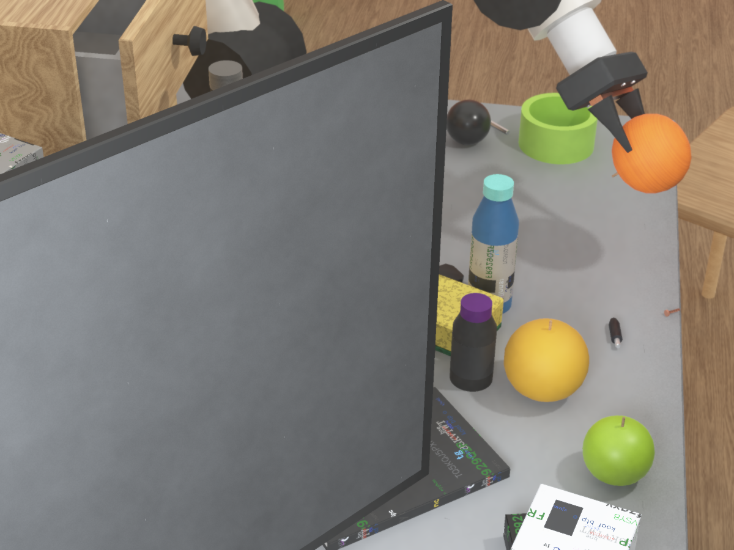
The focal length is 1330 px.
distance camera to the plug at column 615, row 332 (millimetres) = 1355
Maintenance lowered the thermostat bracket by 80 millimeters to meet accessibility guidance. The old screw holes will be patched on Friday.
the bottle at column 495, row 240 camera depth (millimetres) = 1337
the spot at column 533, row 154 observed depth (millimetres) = 1648
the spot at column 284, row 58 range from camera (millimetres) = 1549
